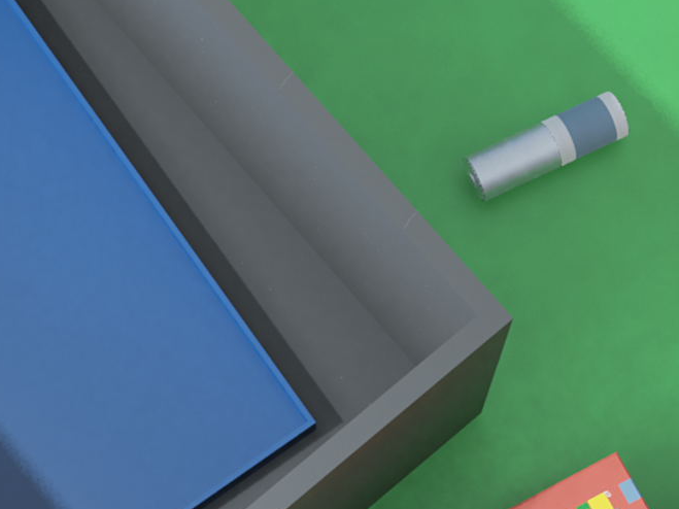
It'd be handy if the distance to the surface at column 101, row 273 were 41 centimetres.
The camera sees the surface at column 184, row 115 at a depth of 82 centimetres.
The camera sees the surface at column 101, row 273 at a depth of 80 centimetres.
